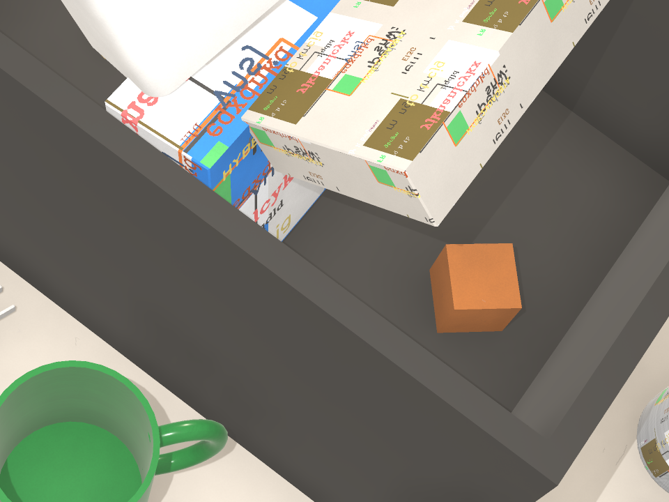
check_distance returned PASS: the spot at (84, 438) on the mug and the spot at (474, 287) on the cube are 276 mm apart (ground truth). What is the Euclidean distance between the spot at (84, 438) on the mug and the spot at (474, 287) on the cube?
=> 276 mm
